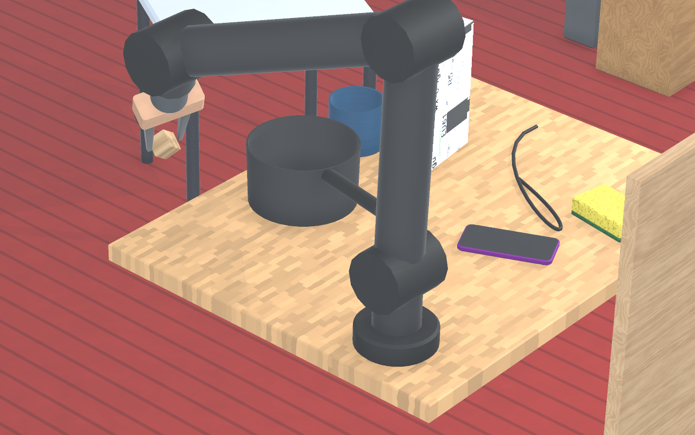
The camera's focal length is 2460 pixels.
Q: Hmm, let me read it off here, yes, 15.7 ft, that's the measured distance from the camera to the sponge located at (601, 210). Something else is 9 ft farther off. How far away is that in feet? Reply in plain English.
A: It works out to 24.7 ft.
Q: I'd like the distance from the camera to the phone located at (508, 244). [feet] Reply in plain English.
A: In camera coordinates, the phone located at (508, 244) has a depth of 15.5 ft.
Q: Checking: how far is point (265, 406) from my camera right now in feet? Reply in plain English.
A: The distance from the camera to point (265, 406) is 20.2 ft.
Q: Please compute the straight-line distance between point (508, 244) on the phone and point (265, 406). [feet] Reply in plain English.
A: From point (508, 244) on the phone to point (265, 406) it is 5.2 ft.
